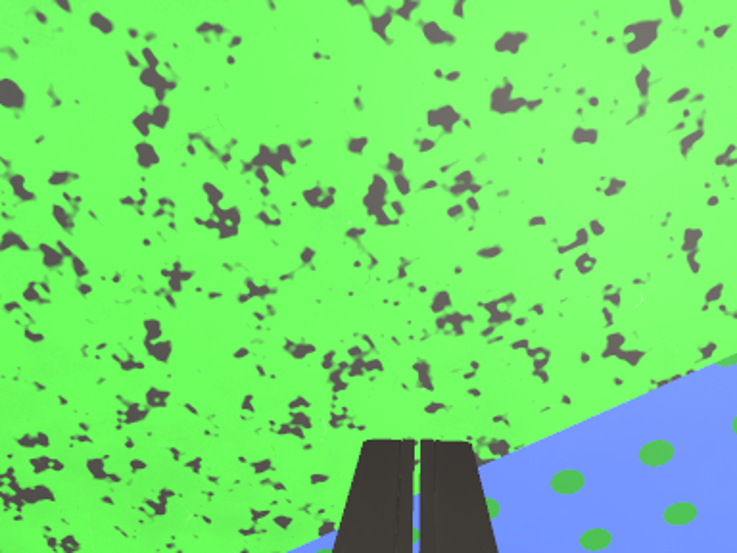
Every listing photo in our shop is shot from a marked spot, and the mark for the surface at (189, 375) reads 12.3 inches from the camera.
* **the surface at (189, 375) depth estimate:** 12.3 inches
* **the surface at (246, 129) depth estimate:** 9.9 inches
